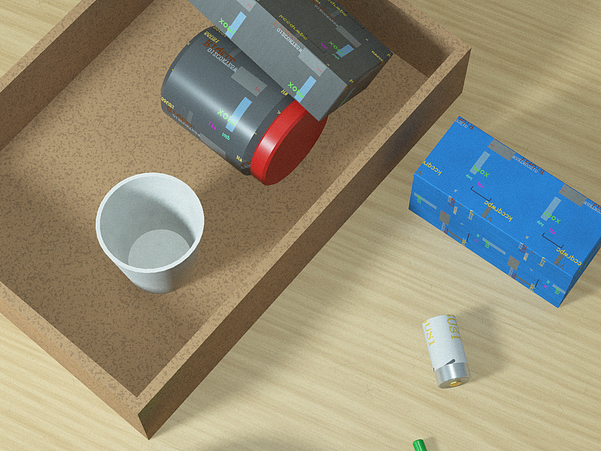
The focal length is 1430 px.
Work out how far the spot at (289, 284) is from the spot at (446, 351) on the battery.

roughly 13.5 cm

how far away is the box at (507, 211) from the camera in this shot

roughly 105.6 cm

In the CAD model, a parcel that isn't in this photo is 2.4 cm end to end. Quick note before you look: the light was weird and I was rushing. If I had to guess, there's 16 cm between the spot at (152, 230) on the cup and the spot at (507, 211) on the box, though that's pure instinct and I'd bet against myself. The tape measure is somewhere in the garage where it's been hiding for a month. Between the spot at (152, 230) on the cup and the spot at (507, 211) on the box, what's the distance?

roughly 27.7 cm

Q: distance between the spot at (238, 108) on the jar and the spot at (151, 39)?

roughly 15.6 cm

